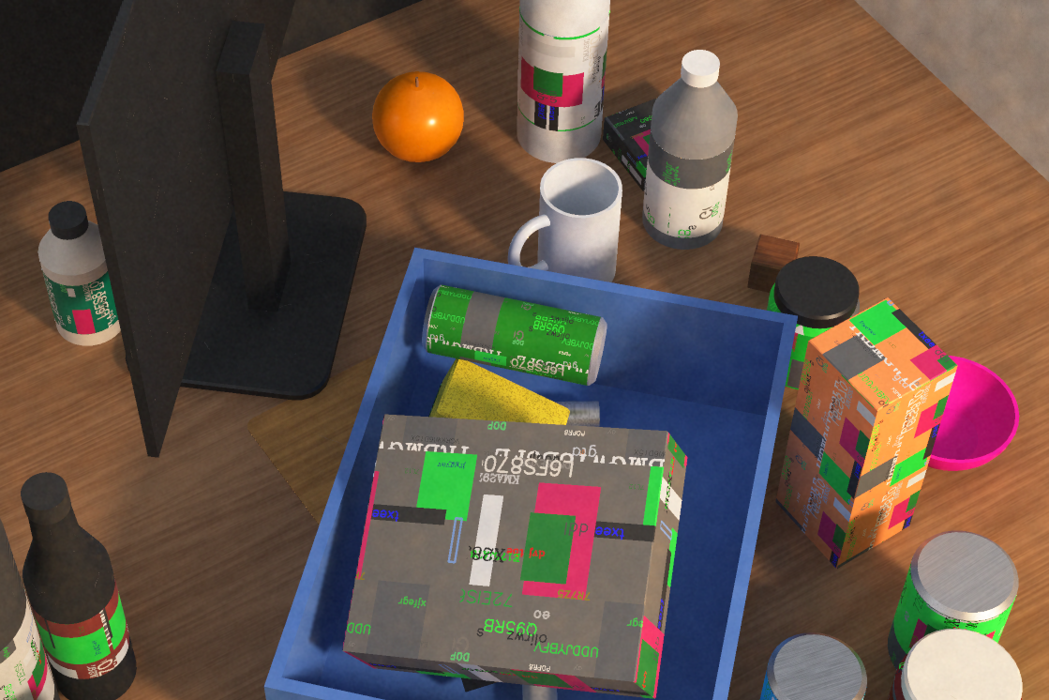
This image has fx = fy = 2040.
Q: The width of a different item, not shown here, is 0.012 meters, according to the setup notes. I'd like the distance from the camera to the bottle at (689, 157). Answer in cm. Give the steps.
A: Physical size ≈ 6.8 cm
Opposite edges: (649, 144), (731, 154)
Size in pixels = √((731 − 649)² + (154 − 144)²) = 83 px
Depth = focal length × physical size / size in pixels = 2040 × 6.8 / 83 = 167.1 cm
